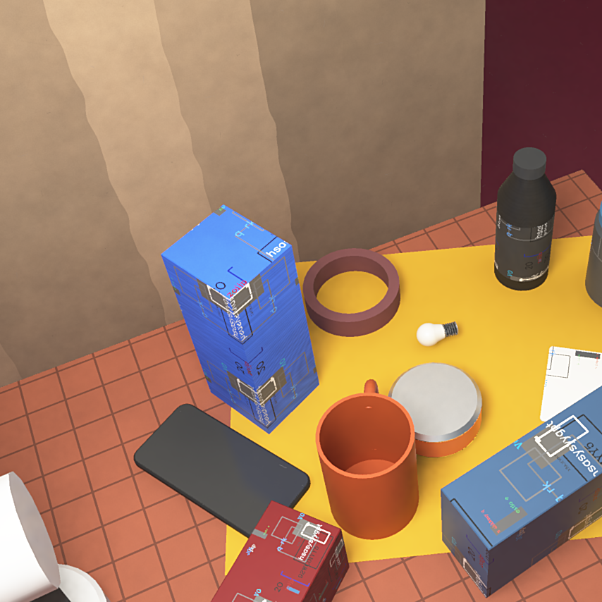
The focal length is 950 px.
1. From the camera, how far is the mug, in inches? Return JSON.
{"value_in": 32.7}
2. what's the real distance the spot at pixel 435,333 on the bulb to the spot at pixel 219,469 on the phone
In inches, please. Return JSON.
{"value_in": 9.4}
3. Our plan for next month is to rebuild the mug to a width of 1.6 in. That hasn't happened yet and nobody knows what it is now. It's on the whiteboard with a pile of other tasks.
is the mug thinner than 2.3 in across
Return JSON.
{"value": false}
